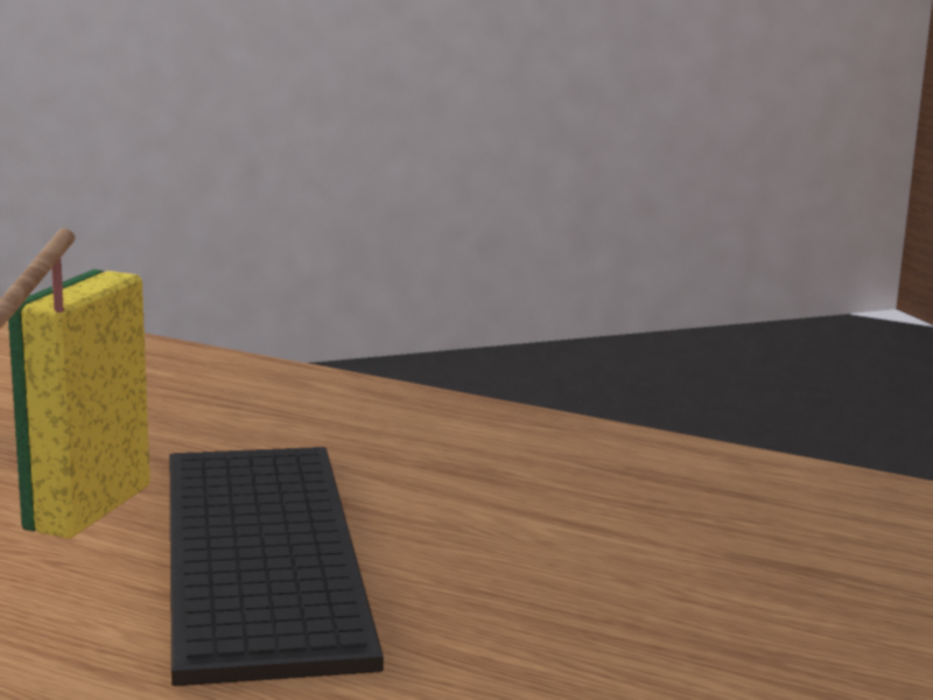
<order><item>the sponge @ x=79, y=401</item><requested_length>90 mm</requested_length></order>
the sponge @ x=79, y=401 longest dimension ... 104 mm
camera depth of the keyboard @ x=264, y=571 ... 1050 mm
